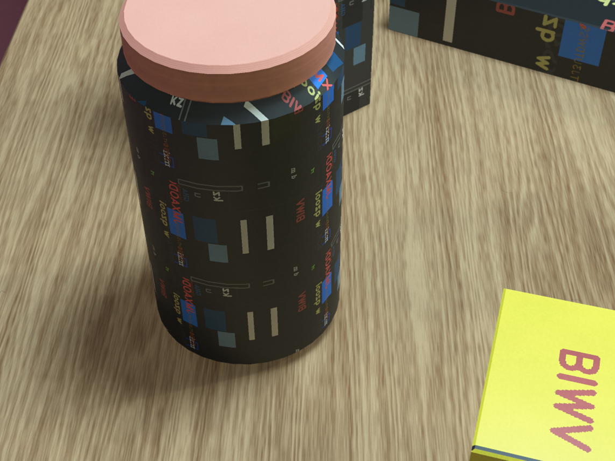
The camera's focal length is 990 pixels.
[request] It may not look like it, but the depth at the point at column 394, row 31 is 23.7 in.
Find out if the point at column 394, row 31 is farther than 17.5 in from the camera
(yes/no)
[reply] Yes.
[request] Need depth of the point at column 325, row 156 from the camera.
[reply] That's 14.1 in.
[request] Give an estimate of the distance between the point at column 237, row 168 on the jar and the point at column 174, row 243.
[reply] Straight line: 2 in.
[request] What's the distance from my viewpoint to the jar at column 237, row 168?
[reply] The camera is 13.3 in from the jar at column 237, row 168.
